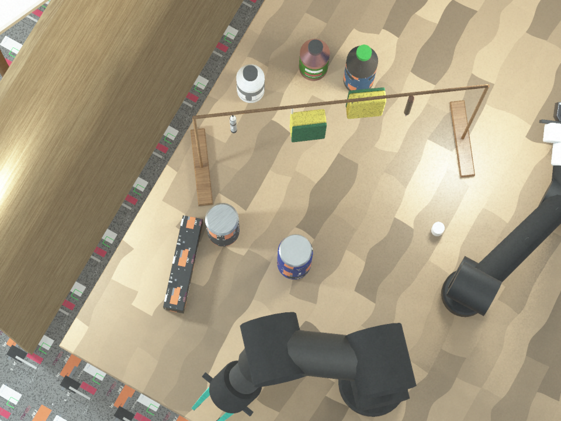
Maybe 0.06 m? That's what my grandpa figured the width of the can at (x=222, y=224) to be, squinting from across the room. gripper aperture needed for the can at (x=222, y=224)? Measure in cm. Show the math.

Depth: about 314.8 cm
Endpoints: (206, 225), (238, 223)
Span in the image = sqrt((238 - 206)^2 + (225 - 223)^2) = 32 px
Focal length: about 1610 px
Actual span = depth * span in the image / focal length = 314.8 * 32 / 1610 = 6.3 cm
